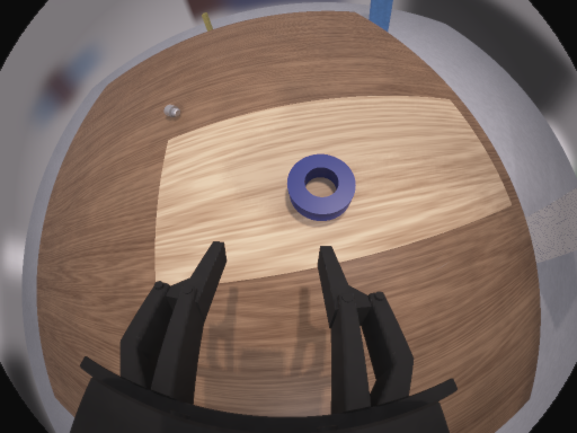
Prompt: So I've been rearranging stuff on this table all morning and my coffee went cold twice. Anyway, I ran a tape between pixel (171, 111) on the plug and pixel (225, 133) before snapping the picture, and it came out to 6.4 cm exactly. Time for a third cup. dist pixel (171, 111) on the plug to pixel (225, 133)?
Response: 6.4 cm

